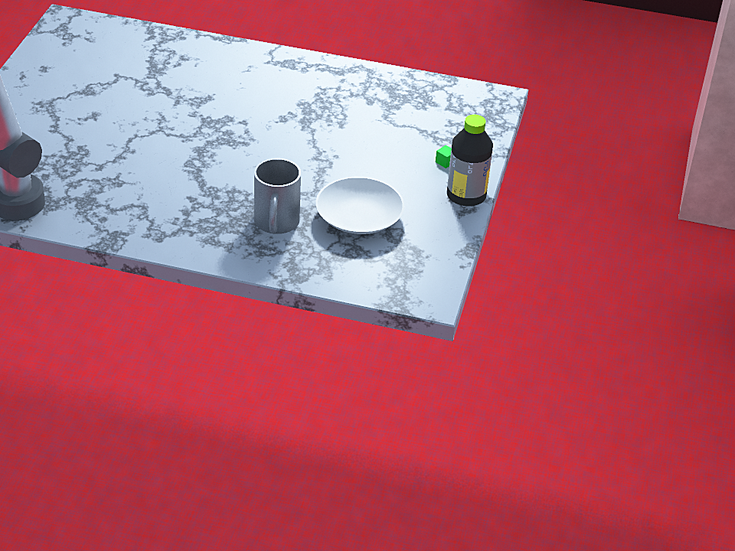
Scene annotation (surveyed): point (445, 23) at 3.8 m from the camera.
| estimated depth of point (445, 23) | 3.8 m. |
